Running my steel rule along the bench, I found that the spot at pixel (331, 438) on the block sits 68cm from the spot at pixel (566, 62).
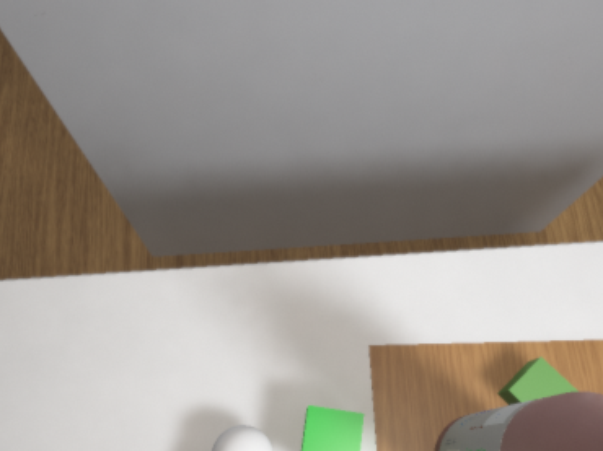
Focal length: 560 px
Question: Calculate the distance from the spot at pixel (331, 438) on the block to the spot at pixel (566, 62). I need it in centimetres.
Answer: Straight line: 68cm.

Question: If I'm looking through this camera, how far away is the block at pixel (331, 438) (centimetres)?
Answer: The depth is 46.4cm.

